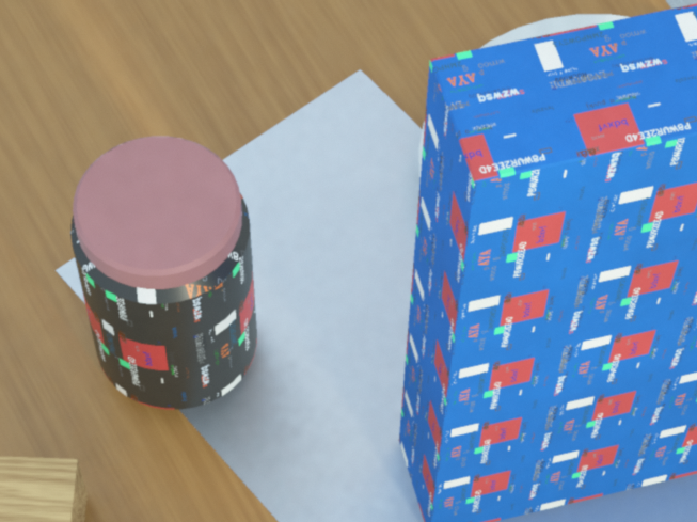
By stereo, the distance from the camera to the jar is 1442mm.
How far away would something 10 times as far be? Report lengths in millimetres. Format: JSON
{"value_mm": 14420}

